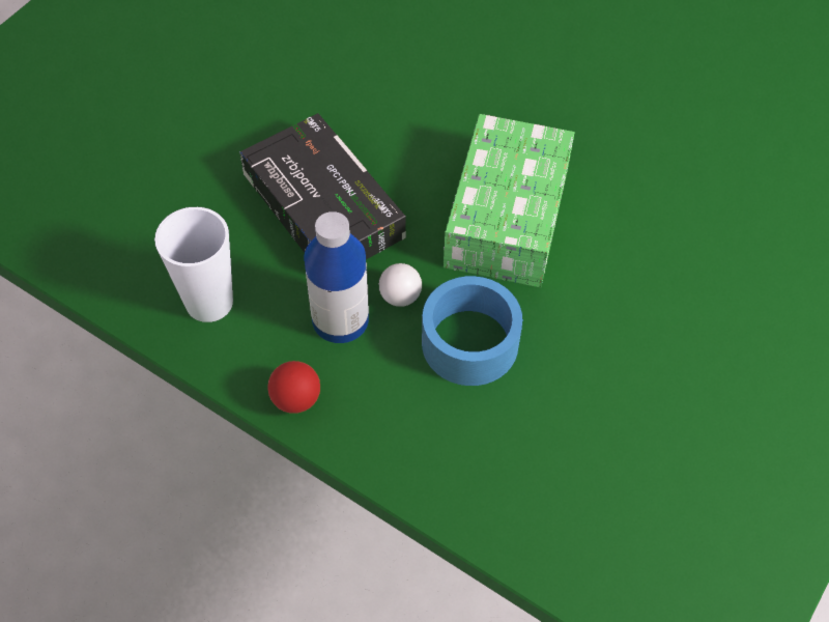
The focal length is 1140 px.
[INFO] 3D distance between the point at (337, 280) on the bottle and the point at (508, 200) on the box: 0.214 m.
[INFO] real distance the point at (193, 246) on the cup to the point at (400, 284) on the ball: 0.205 m.
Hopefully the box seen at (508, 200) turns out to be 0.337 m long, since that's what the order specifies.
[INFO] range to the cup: 1.113 m.
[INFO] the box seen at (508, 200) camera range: 1.145 m.
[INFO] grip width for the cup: 0.06 m.
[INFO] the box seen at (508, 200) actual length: 0.17 m.
